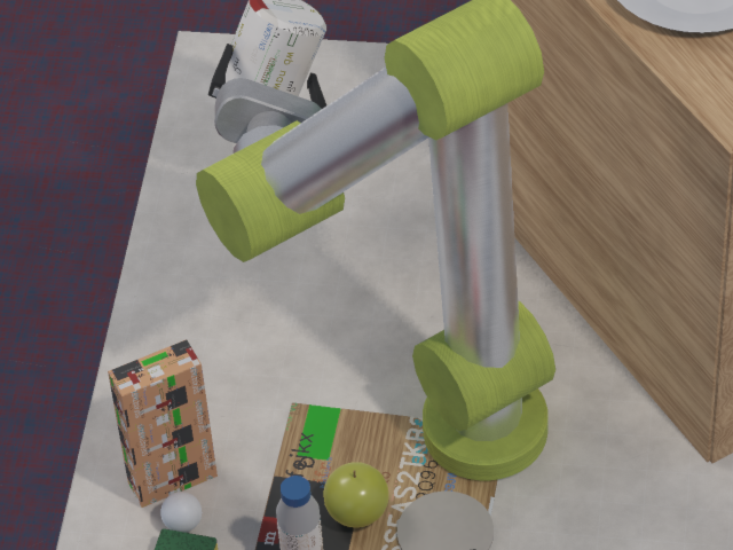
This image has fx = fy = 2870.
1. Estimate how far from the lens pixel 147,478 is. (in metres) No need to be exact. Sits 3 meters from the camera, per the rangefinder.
Using the given value, 3 meters.
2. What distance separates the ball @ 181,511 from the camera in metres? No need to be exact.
3 meters from the camera.
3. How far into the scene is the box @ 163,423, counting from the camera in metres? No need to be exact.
The depth is 2.9 meters.
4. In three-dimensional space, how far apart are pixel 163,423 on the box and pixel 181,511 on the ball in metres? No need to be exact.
I get 0.1 meters.
